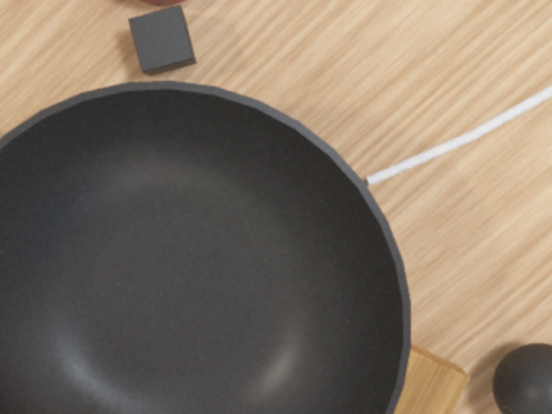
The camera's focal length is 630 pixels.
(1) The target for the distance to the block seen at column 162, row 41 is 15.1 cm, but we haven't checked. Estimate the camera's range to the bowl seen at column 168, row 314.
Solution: 28 cm.
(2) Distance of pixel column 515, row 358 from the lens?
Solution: 27.5 cm.
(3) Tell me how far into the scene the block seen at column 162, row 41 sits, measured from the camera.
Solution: 24.7 cm.
